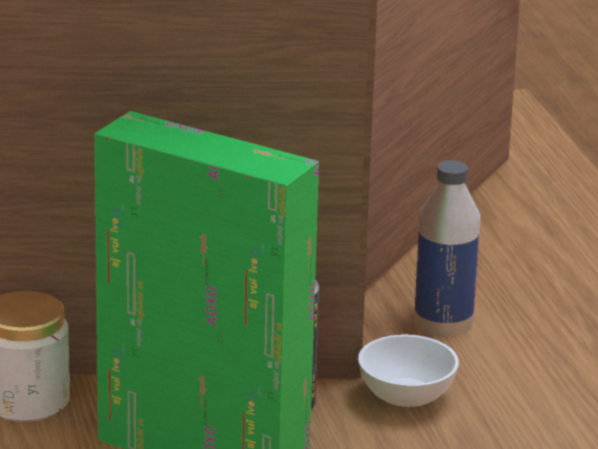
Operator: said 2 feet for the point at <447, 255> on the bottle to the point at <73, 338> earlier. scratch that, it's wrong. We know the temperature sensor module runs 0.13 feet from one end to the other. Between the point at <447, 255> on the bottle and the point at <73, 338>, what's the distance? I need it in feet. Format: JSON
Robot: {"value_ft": 1.2}
